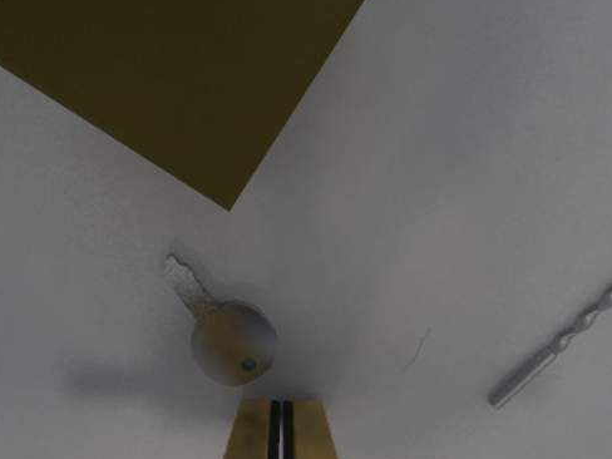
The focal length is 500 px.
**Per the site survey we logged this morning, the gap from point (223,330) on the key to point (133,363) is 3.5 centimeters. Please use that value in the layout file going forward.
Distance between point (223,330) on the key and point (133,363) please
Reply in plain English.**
The distance from point (223,330) on the key to point (133,363) is 3.5 centimeters.

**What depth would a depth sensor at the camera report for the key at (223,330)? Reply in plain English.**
In camera coordinates, the key at (223,330) has a depth of 16.4 centimeters.

